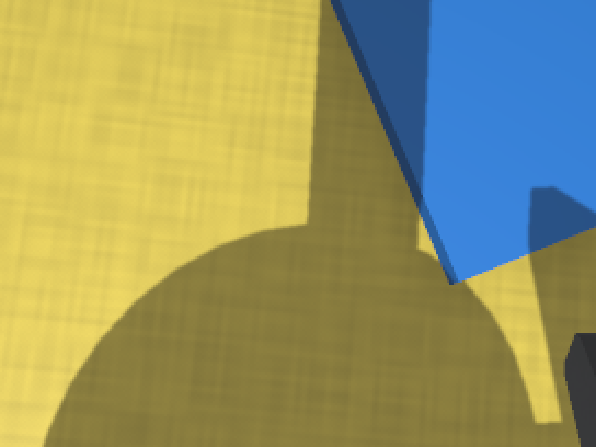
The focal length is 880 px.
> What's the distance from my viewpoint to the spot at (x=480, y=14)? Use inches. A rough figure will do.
6
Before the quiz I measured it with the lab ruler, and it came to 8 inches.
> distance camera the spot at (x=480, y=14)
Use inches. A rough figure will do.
8
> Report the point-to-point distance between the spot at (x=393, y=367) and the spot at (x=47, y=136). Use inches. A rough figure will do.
4
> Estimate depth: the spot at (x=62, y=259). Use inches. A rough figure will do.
7
